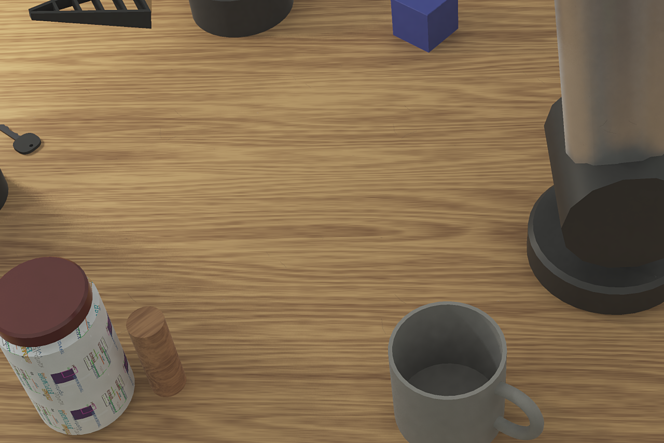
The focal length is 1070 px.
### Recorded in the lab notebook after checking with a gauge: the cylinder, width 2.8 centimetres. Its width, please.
2.8 centimetres.

